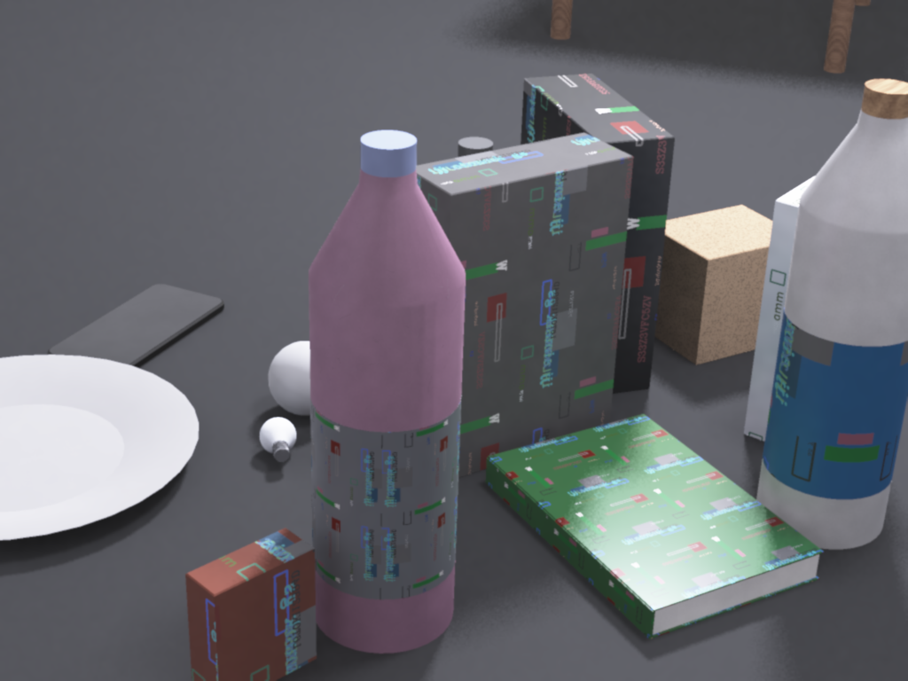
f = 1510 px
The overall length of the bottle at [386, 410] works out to 0.32 m.
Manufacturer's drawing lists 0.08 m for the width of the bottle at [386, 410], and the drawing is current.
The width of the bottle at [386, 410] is 0.08 m.
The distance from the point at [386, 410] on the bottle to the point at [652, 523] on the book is 0.24 m.
